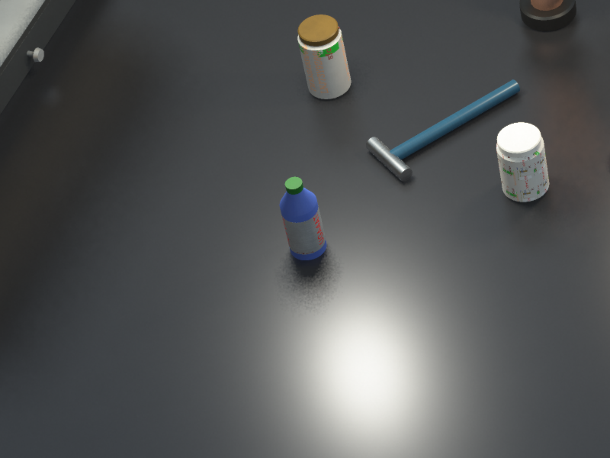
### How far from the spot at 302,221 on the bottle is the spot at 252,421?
0.38 m

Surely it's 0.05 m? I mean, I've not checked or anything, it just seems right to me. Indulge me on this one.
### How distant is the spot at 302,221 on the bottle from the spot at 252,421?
0.38 m

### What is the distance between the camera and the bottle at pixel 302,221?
4.54 m

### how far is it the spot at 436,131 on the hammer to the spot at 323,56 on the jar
0.25 m

